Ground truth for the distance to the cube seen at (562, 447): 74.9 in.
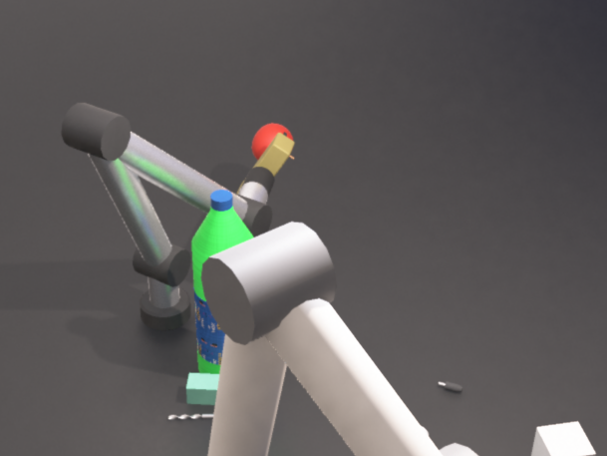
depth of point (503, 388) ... 84 in
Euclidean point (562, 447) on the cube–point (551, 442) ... 0.8 in
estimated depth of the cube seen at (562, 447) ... 74.9 in
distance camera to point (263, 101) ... 121 in
